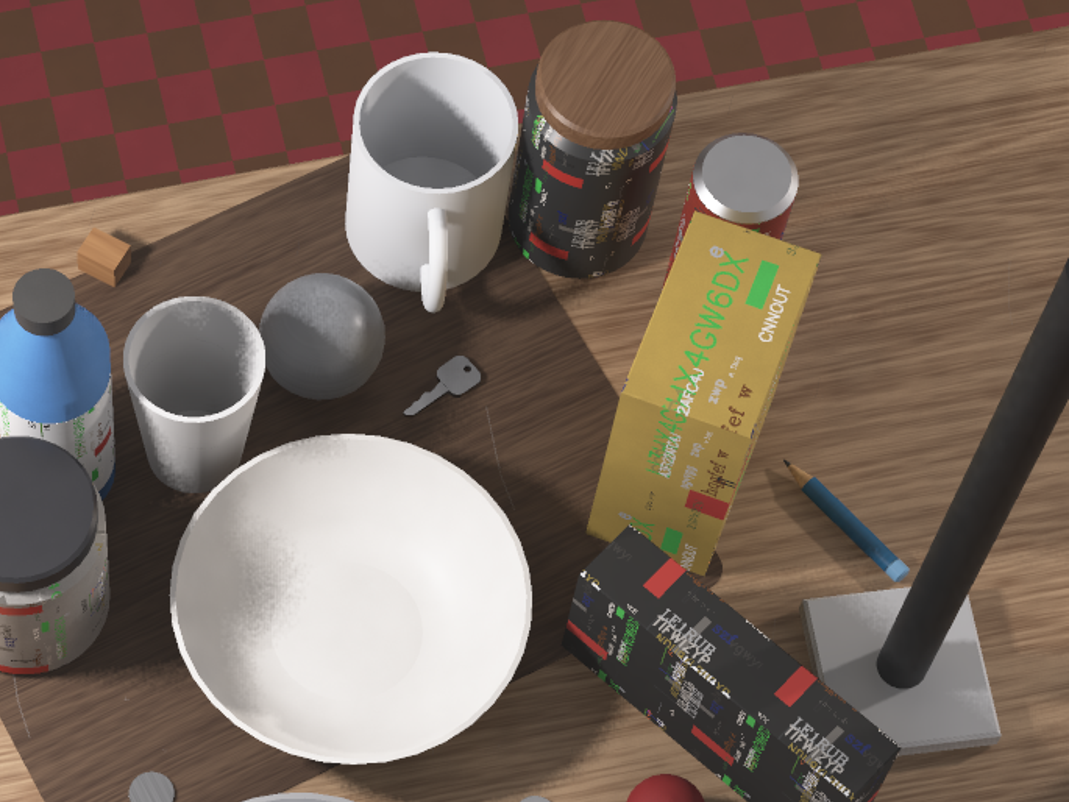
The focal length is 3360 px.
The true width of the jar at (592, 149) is 0.07 metres.
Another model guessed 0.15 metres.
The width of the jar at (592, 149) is 0.07 metres.
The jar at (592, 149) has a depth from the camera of 1.7 metres.
